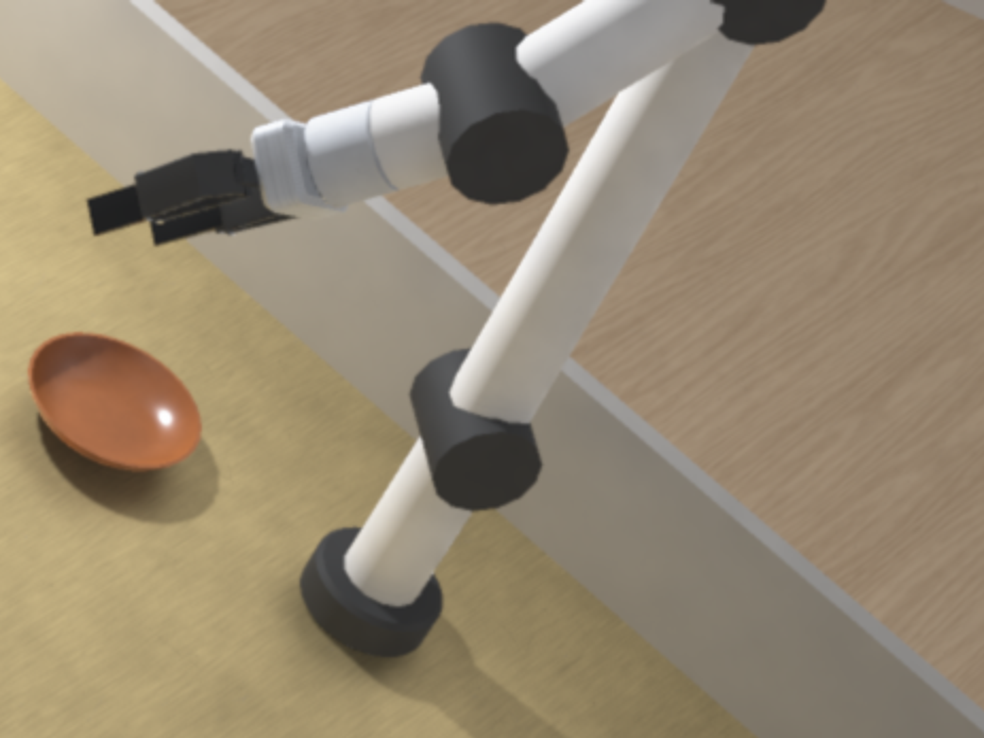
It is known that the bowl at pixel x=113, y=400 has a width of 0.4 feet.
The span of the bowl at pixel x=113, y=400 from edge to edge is 0.4 feet.
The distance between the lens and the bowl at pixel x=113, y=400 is 9.2 feet.
